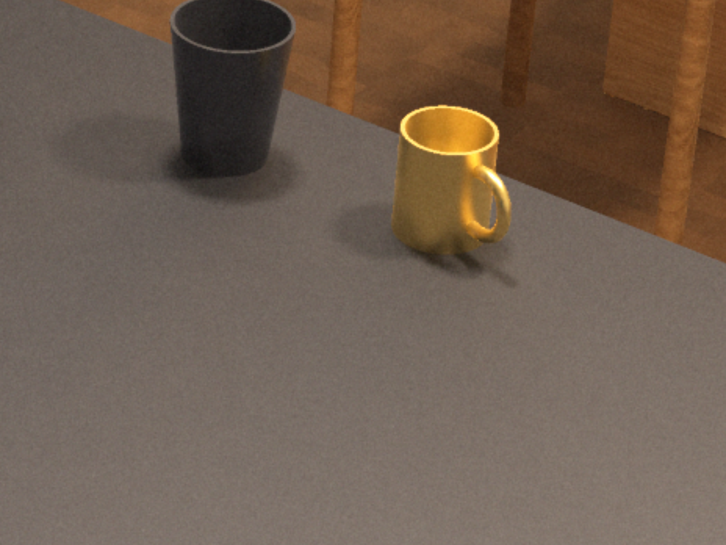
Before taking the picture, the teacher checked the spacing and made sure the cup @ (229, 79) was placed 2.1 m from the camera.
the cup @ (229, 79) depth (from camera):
2.1 m
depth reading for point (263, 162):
2.2 m
